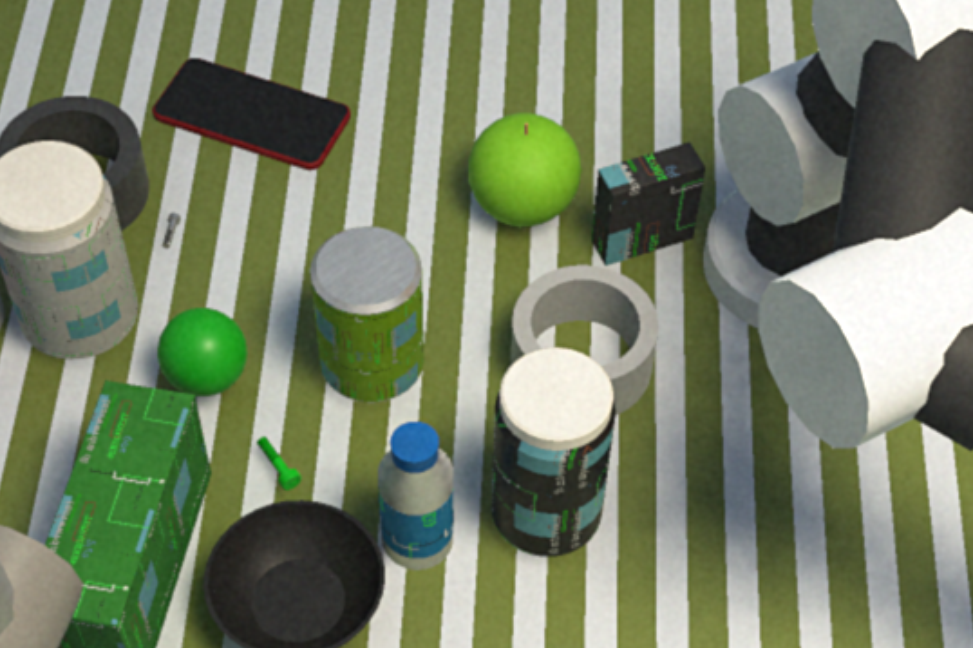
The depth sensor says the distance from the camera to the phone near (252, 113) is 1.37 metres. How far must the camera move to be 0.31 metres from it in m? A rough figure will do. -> That would be 1.06 metres.
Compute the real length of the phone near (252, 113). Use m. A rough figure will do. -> 0.14 metres end to end.
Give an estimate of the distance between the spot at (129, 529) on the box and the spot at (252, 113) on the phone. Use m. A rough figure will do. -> It comes to 0.43 metres.
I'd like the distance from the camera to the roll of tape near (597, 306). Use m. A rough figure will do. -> 1.26 metres from the camera.
